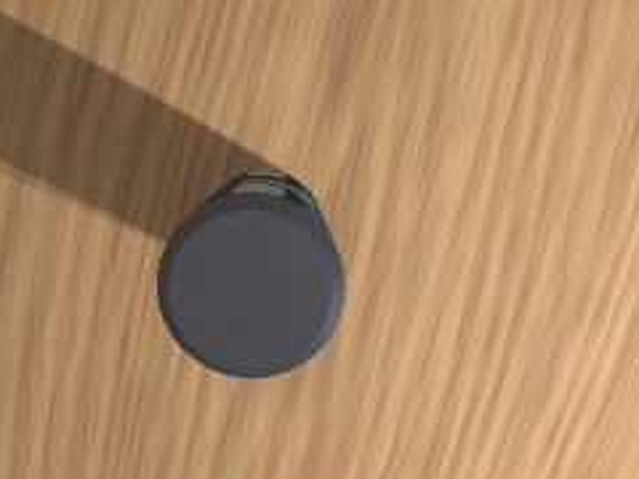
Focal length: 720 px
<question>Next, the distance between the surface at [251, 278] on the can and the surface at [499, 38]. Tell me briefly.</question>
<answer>Roughly 19 centimetres.</answer>
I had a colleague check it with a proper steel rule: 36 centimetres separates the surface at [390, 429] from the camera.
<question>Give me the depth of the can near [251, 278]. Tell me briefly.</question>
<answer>The camera is 20 centimetres from the can near [251, 278].</answer>
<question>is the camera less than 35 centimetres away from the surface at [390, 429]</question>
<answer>No</answer>
